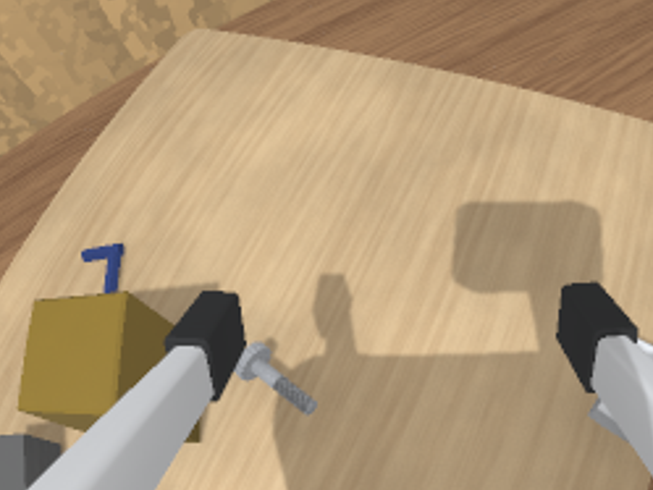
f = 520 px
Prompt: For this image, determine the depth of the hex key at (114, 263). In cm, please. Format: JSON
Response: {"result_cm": 21.4}

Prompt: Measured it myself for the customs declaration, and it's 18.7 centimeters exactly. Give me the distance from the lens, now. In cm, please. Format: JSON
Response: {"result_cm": 18.7}

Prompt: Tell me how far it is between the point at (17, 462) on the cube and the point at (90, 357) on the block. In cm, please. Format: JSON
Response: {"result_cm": 6.3}

